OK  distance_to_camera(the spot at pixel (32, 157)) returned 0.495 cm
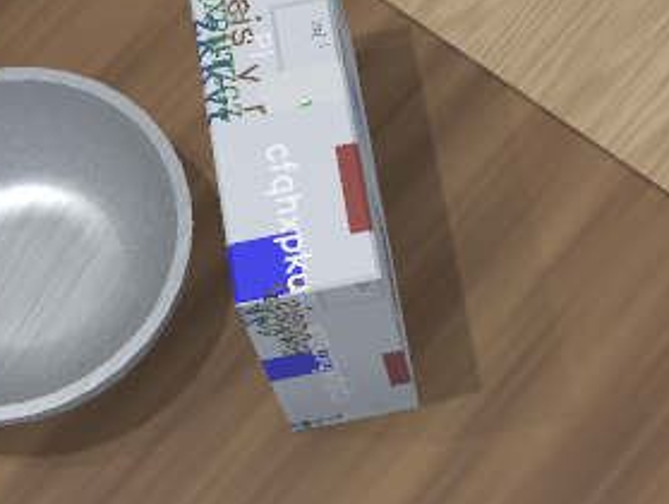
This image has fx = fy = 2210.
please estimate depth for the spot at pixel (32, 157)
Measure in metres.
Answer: About 0.495 meters, going by the photo. Is 0.495 cm a typo?
